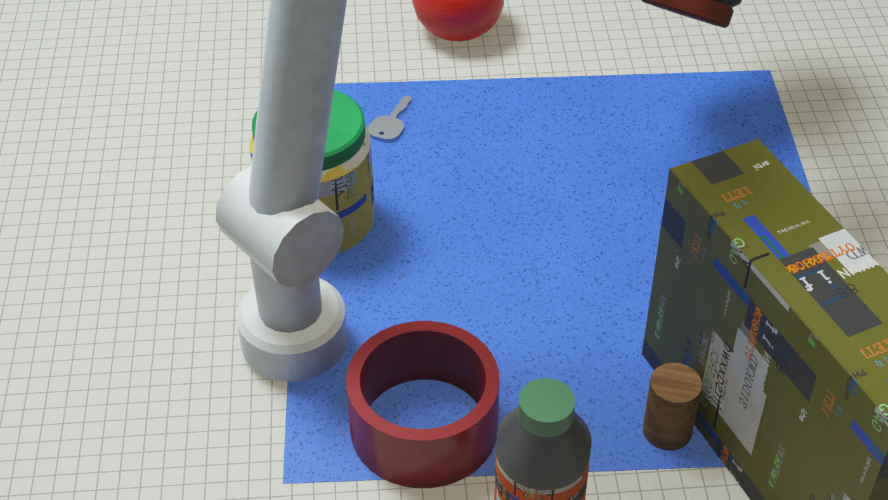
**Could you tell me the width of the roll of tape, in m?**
0.089 m

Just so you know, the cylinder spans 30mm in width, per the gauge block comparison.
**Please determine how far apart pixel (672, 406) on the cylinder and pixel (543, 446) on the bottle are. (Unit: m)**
0.117 m

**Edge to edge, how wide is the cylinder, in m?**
0.03 m

